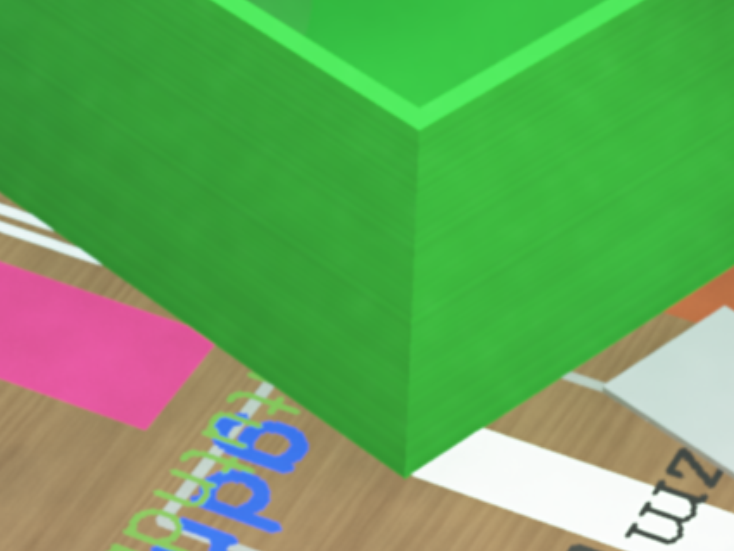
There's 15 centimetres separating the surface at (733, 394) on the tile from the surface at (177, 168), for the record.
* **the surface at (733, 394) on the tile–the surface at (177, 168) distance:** 15 centimetres
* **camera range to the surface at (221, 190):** 92.9 centimetres
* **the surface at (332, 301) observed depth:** 91.5 centimetres
